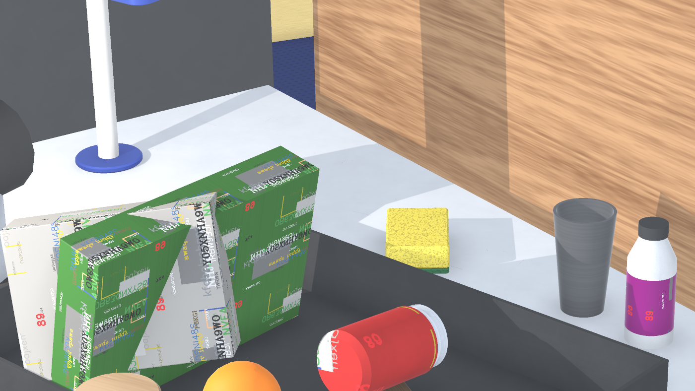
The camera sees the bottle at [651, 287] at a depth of 194 cm.
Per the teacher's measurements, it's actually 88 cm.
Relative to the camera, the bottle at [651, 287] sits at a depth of 88 cm.
